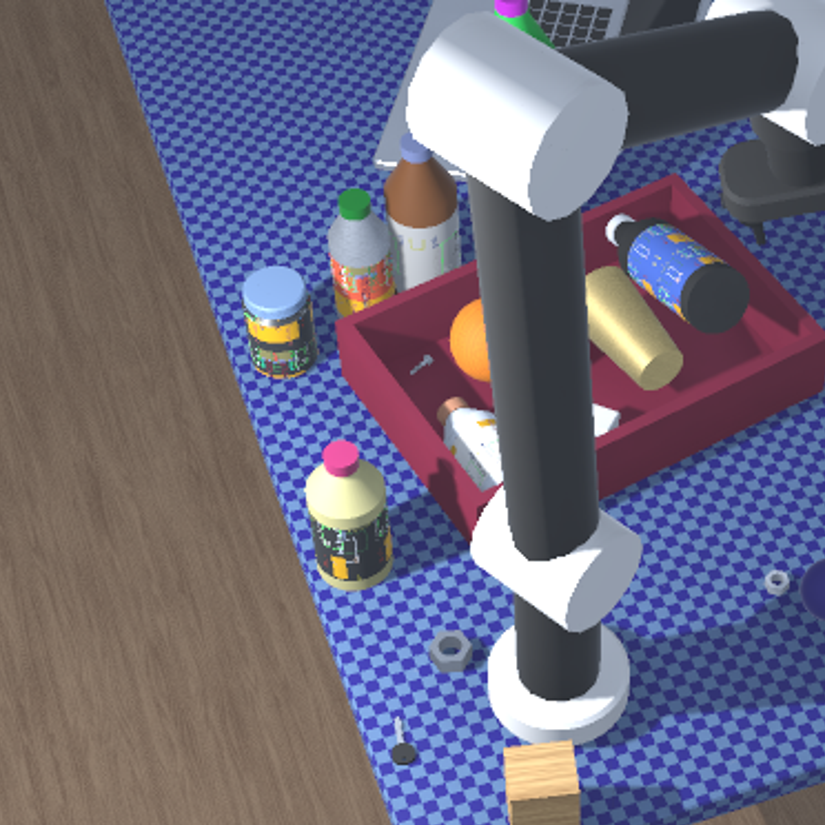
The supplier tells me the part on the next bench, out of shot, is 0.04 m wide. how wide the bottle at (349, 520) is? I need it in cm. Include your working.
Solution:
Distance ≈ 186.1 cm
Endpoints: (311, 520), (386, 511)
Size in pixels = √((386 − 311)² + (520 − 511)²) = 76 px
Focal length ≈ 2180 px
Physical size = distance × size in pixels ÷ focal length = 186.1 × 76 ÷ 2180 = 6.5 cm
